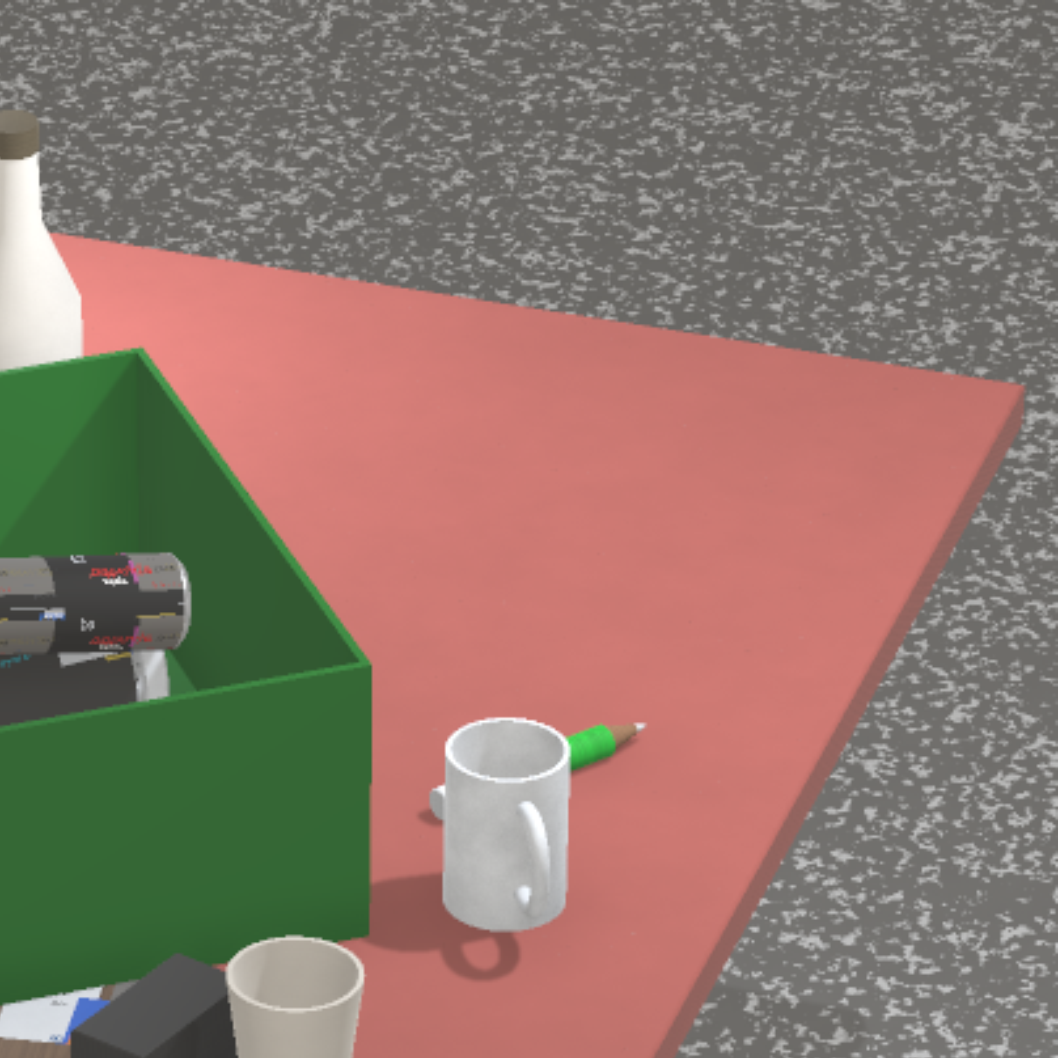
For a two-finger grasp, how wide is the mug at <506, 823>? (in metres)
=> 0.06 metres
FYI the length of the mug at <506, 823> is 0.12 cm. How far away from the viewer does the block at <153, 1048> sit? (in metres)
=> 3.76 metres
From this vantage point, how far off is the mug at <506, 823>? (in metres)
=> 3.91 metres
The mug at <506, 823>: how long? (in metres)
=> That 0.12 cm doesn't fit this picture. I'd estimate 0.12 metres.
